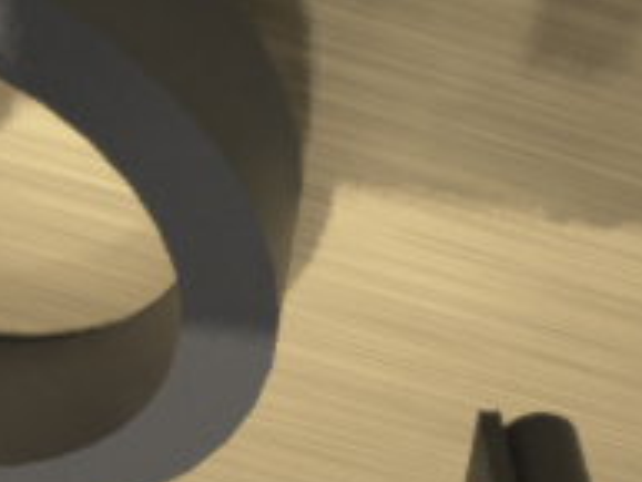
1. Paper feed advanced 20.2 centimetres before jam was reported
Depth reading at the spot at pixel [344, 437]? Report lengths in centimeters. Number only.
21.2
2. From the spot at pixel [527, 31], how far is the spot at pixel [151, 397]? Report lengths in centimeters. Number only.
6.6
